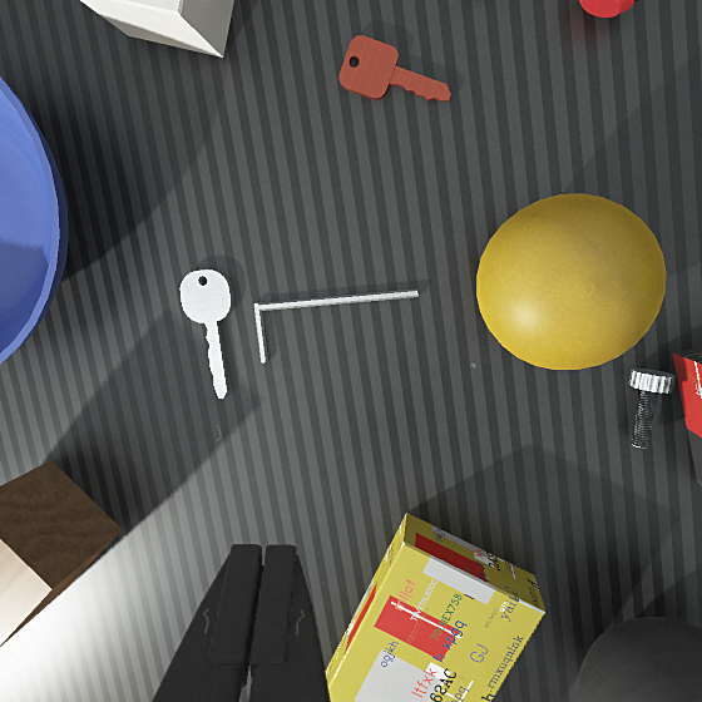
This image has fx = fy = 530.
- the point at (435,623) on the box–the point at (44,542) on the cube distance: 16 centimeters
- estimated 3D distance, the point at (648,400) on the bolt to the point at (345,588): 15 centimeters
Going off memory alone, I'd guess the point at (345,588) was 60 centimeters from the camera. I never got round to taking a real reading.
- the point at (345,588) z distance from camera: 23 centimeters
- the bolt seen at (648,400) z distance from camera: 19 centimeters
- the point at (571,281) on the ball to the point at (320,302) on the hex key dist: 10 centimeters
